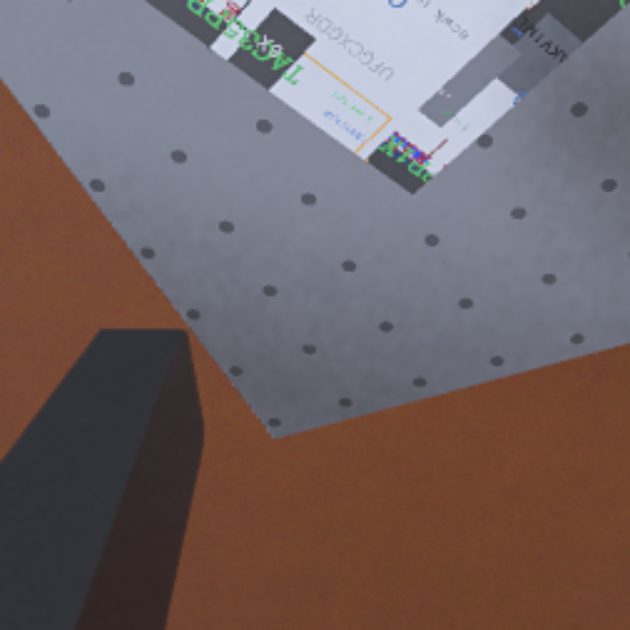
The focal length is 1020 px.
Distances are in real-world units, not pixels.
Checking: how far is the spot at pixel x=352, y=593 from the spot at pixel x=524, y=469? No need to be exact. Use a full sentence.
The spot at pixel x=352, y=593 and the spot at pixel x=524, y=469 are 17 in apart.

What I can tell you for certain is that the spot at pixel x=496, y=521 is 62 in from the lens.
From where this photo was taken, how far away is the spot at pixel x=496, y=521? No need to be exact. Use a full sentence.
In camera coordinates, the spot at pixel x=496, y=521 has a depth of 62 in.

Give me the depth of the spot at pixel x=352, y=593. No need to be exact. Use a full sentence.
Seen from the camera, the spot at pixel x=352, y=593 lies at a depth of 68 in.

